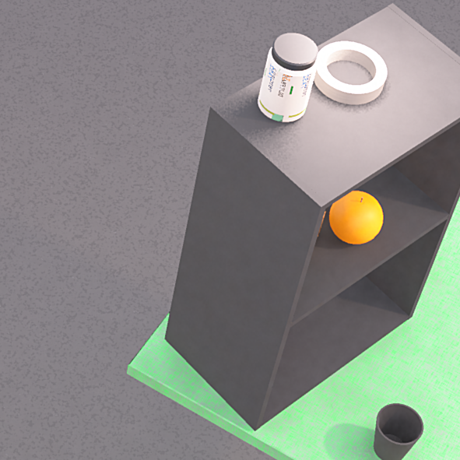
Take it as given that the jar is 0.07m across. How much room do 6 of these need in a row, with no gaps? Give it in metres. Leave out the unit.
0.42

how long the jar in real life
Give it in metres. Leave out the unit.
0.13

